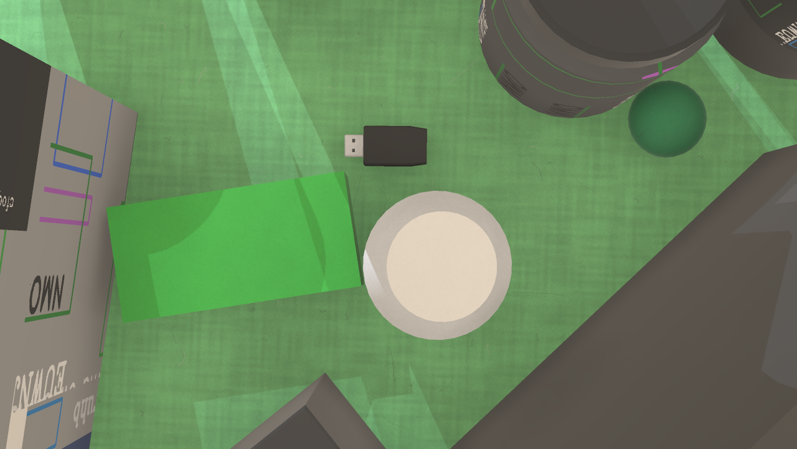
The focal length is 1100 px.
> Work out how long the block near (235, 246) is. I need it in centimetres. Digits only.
8.4
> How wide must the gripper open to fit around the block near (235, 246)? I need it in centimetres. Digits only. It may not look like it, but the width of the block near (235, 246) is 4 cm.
4
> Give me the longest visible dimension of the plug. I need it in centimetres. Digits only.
3
